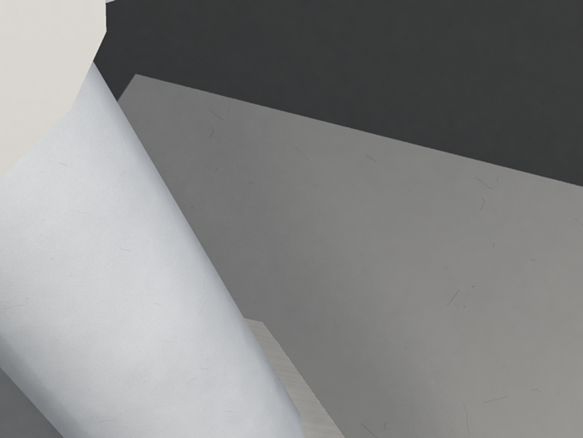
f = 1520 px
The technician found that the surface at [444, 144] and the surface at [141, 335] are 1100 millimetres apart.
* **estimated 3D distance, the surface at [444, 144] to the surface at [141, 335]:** 1100 millimetres
